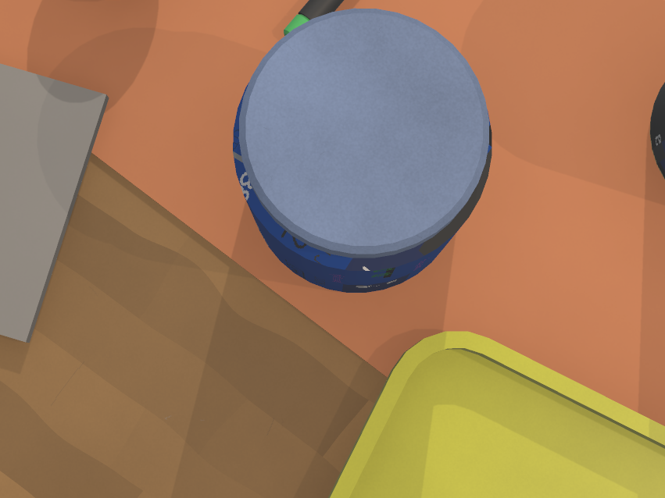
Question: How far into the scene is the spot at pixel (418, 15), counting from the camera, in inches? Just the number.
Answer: 18.3

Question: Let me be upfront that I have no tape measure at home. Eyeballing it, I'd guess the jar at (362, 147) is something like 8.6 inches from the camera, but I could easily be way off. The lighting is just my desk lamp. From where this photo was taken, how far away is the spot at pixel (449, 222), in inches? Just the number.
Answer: 14.1

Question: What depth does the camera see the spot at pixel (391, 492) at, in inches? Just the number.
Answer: 17.5

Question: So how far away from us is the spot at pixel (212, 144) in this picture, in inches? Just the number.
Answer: 18.1

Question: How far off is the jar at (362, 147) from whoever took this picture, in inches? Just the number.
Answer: 13.7

